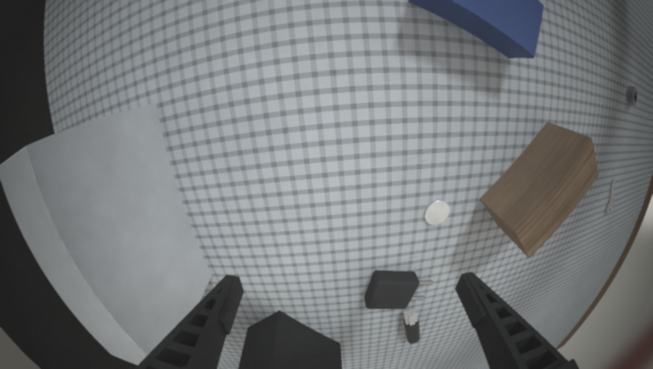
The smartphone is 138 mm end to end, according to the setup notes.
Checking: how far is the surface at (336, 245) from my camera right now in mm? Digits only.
169
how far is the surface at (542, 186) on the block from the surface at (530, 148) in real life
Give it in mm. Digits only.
39
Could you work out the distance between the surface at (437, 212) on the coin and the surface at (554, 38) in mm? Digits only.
169
